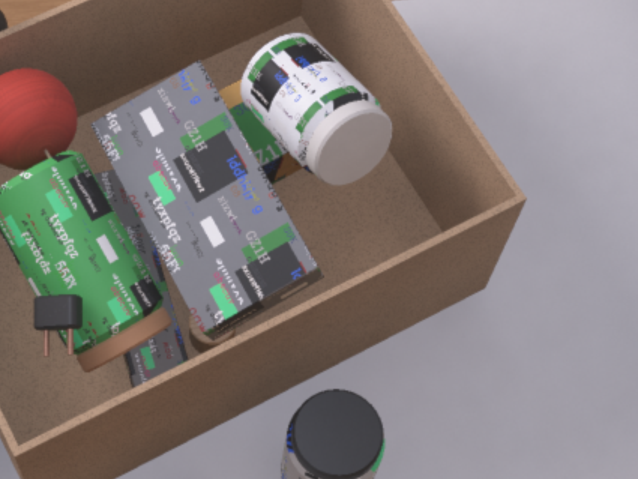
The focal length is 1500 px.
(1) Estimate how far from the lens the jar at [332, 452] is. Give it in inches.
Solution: 41.4 inches
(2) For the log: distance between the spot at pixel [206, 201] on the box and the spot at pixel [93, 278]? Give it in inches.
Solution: 4.1 inches
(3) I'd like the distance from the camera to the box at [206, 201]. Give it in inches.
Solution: 43.5 inches
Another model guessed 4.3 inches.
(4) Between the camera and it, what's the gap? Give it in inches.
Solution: 43.5 inches
